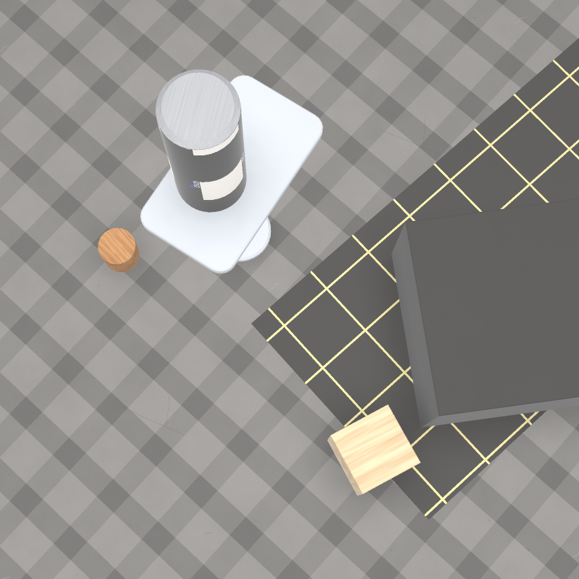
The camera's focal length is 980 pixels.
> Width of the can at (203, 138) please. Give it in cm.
5.1 cm
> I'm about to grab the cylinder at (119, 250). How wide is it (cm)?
3.2 cm
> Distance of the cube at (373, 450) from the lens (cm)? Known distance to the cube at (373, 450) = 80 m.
I think there's been a mix-up: it looks like 79.8 cm, not 80 m.
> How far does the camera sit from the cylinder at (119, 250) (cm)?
86.3 cm
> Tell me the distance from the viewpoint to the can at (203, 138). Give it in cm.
59.9 cm
